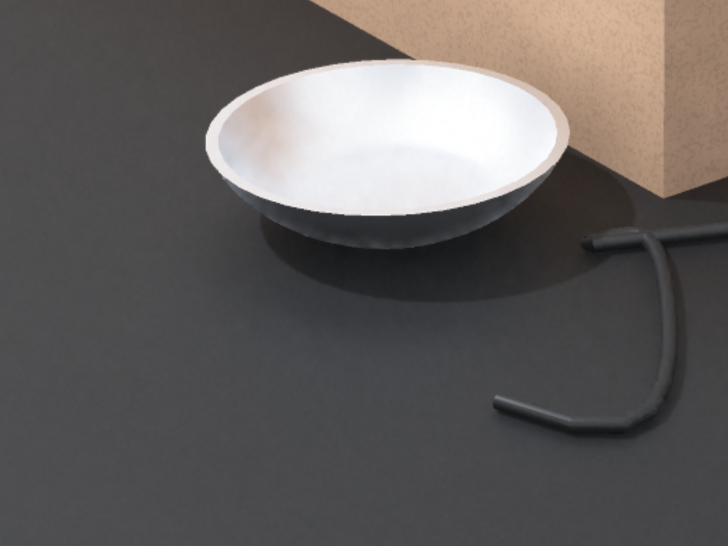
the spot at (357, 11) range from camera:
38 in
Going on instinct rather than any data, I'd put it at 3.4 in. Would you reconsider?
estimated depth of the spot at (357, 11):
38 in
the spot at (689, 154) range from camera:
34.3 in
